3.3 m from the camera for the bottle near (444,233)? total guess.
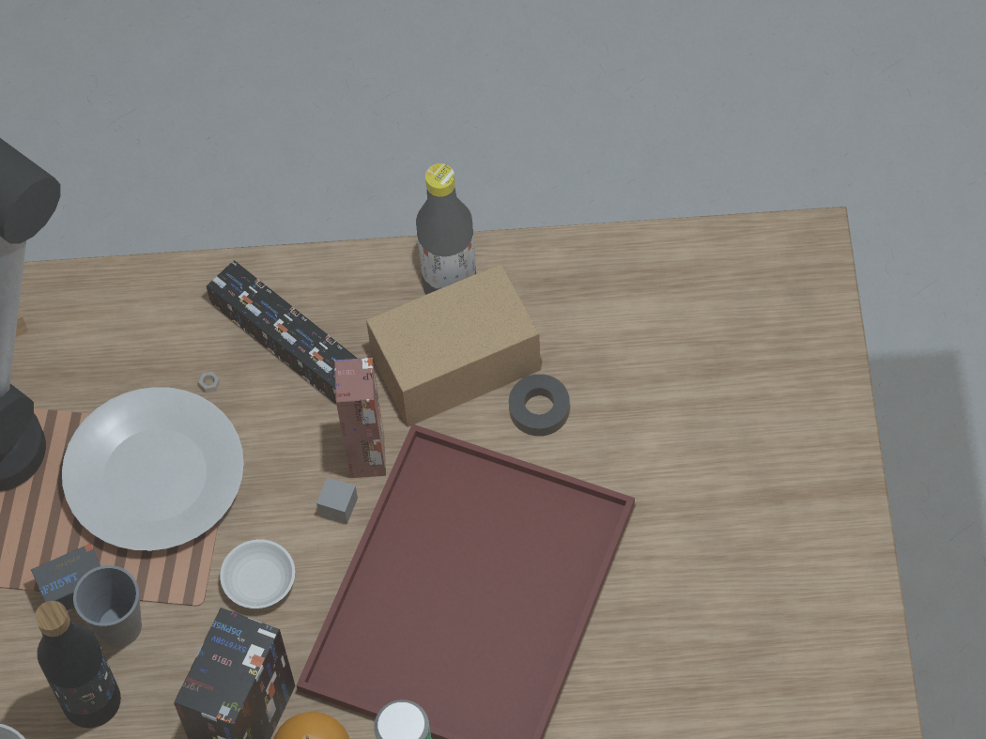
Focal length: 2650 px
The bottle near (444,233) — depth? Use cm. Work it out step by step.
True span ≈ 5.7 cm
Opposite edges: (417, 230), (471, 224)
Apparent span = √((471 - 417)² + (230 - 224)²) = 54 px
Depth = focal length · true span / apparent span = 2650 · 5.7 / 54 = 279.7 cm
